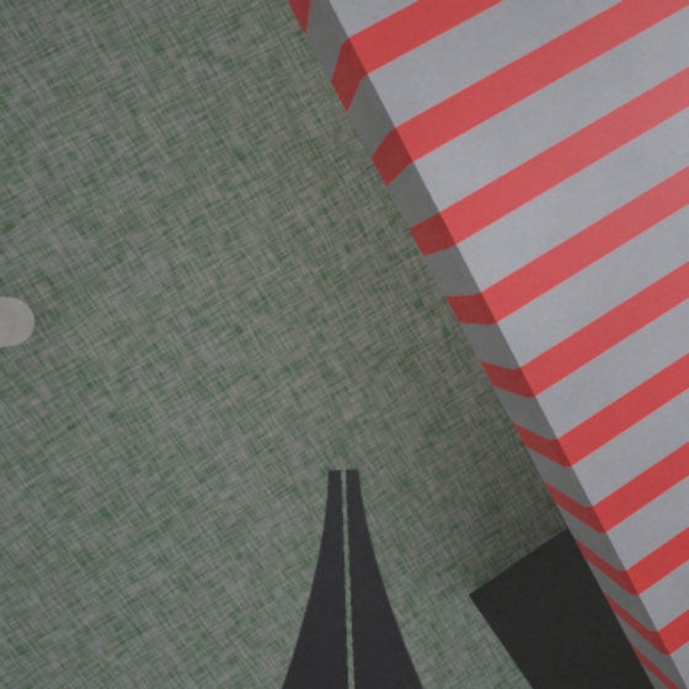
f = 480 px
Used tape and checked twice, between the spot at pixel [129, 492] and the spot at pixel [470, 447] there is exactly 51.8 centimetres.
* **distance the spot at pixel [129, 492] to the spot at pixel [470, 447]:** 51.8 centimetres
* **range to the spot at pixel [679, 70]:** 11.7 centimetres
